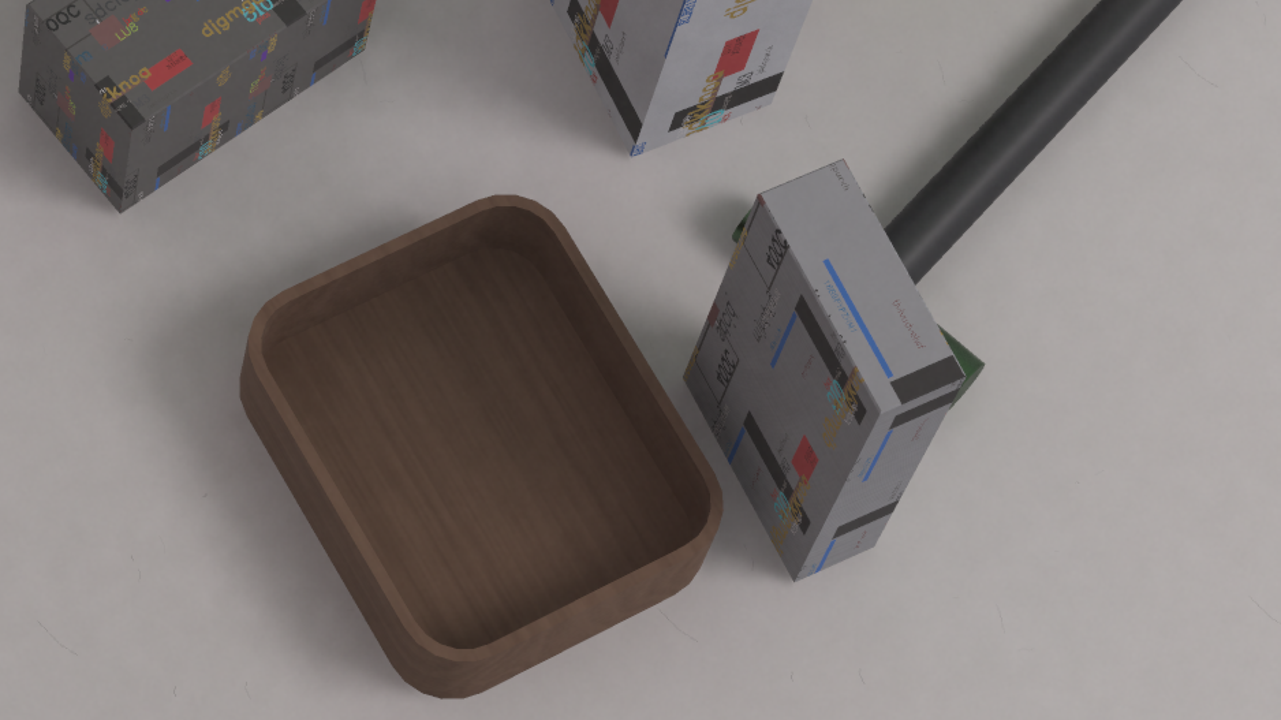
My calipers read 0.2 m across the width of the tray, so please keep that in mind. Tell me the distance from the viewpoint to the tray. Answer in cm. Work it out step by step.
Actual span ≈ 20.0 cm (from the question)
Endpoints: (317, 536), (638, 350)
Apparent span = √((638 − 317)² + (536 − 350)²) = 371 px
Focal length ≈ 5050 px
Distance = focal length × actual span ÷ apparent span = 5050 × 20.0 ÷ 371 = 272.2 cm
